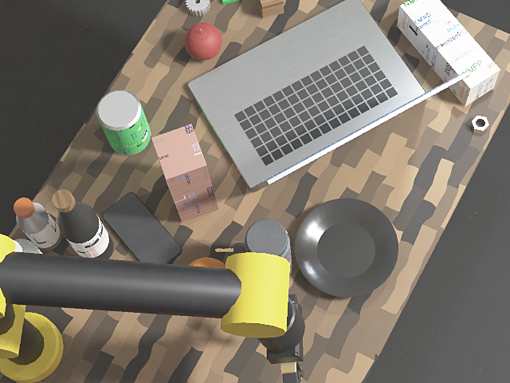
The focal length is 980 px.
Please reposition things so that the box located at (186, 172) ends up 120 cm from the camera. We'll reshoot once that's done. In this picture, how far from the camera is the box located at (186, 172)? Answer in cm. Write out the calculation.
True size ≈ 6.6 cm
Edges: (165, 180), (207, 165)
Size in the image = √((207 - 165)² + (180 - 165)²) = 45 px
Depth = focal length · true size / size in the image = 980 · 6.6 / 45 = 143.7 cm
